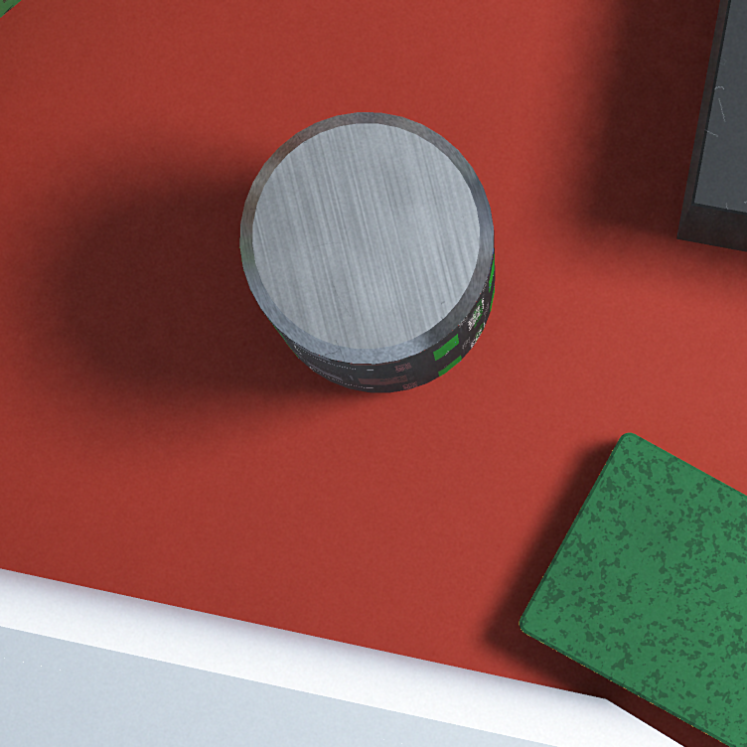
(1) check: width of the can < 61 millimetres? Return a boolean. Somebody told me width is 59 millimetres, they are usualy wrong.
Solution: False.
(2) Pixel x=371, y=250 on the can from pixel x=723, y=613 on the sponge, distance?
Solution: Looks like 173 millimetres.
